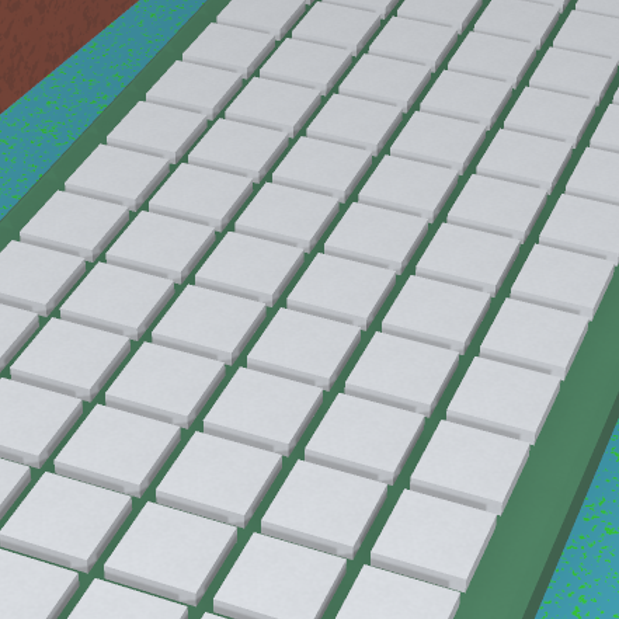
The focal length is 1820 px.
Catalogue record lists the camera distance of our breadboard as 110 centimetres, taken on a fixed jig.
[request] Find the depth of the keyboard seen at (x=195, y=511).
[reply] About 29.9 centimetres
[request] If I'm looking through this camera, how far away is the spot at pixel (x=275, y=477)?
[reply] About 30.7 centimetres
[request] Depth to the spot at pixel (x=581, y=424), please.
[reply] About 31.9 centimetres
